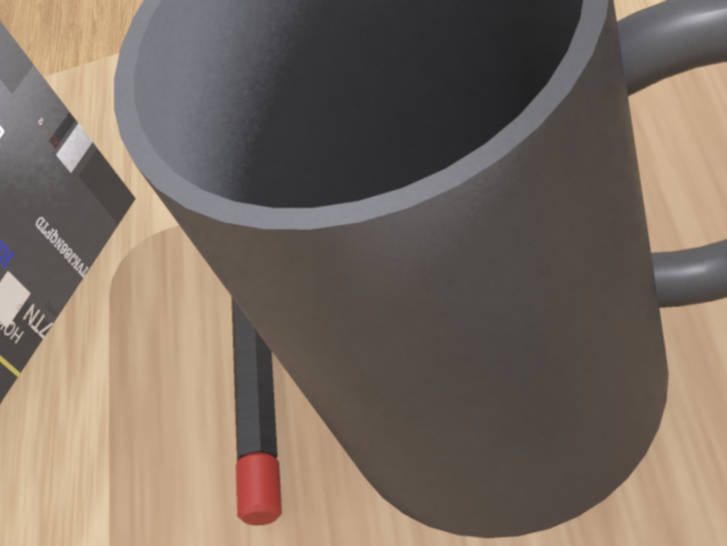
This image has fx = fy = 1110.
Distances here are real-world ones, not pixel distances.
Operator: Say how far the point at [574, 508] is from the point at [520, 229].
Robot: Approximately 84 mm.
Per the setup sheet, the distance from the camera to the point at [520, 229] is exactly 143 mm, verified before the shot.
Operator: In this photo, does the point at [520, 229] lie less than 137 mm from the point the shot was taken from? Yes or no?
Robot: No.
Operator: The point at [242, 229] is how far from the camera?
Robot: Approximately 139 mm.
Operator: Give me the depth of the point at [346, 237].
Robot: Approximately 135 mm.
